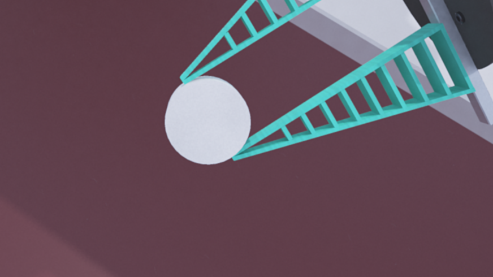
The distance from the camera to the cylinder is 228 mm.
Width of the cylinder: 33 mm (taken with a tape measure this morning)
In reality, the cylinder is 33 mm wide.
